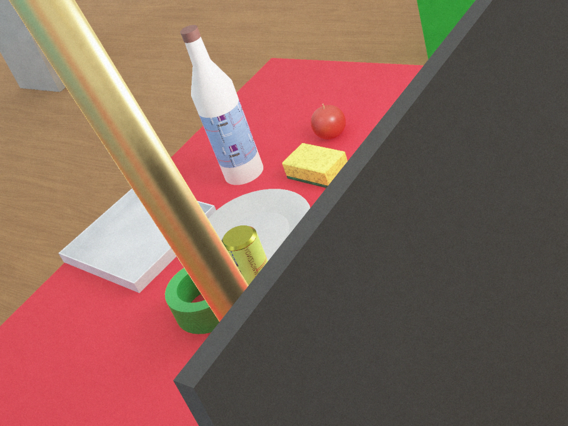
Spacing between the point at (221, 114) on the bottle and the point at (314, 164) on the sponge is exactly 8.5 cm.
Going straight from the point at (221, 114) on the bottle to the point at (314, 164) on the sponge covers 8.5 cm.
